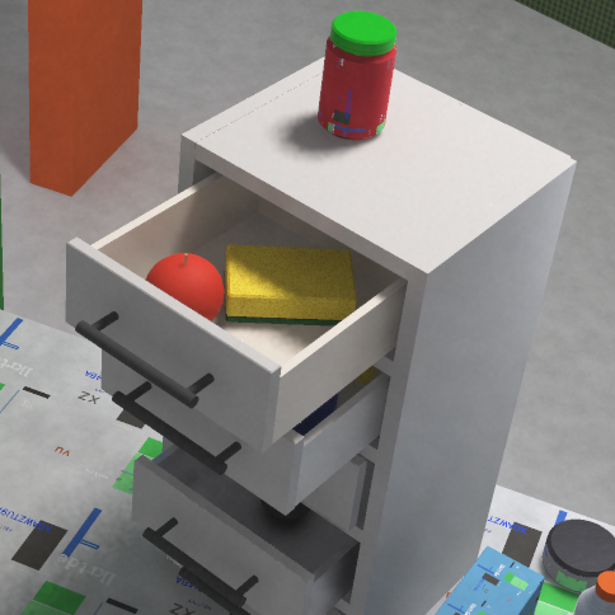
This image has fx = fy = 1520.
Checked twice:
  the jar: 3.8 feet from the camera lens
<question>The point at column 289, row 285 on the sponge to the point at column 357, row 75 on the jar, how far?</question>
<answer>About 0.6 feet</answer>
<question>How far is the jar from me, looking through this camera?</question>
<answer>3.8 feet</answer>
